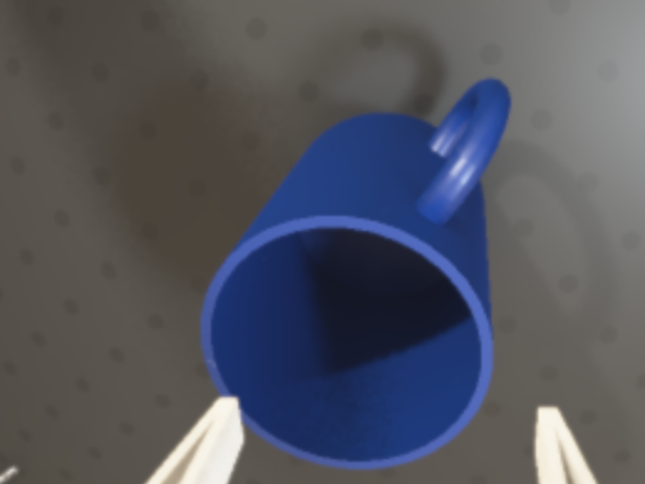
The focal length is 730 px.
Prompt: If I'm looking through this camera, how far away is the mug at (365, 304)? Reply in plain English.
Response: Relative to the camera, the mug at (365, 304) sits at a depth of 0.303 meters.

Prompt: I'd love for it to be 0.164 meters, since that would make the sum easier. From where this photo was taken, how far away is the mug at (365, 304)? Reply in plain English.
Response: Seen from the camera, the mug at (365, 304) lies at a depth of 0.303 meters.

